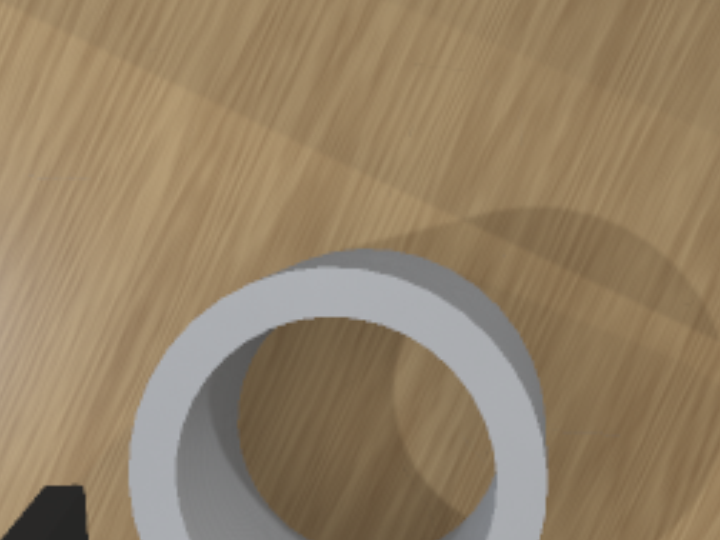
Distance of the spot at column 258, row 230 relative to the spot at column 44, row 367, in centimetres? 7.5cm
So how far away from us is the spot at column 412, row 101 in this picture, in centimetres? 26.8cm
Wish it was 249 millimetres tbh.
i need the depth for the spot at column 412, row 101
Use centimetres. 26.8cm
